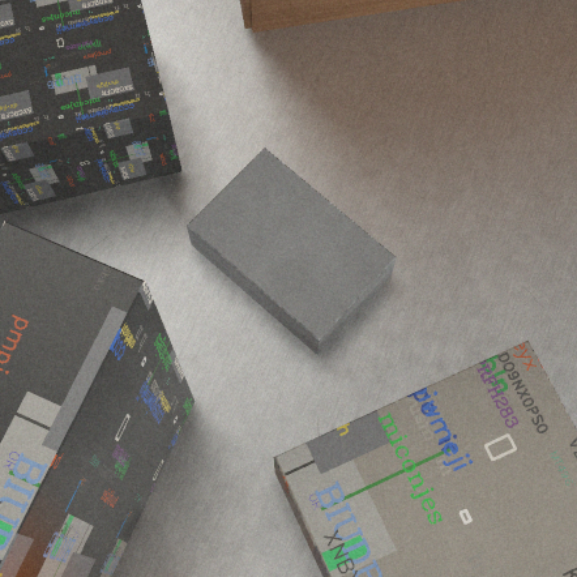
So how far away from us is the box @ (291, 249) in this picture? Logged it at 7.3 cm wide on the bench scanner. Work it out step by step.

Actual size ≈ 7.3 cm, as given
Endpoints: (249, 295), (331, 202)
Size in the image = √((331 − 249)² + (295 − 202)²) = 124 px
Focal length ≈ 1040 px
Depth = focal length × actual size ÷ size in the image = 1040 × 7.3 ÷ 124 = 61.2 cm
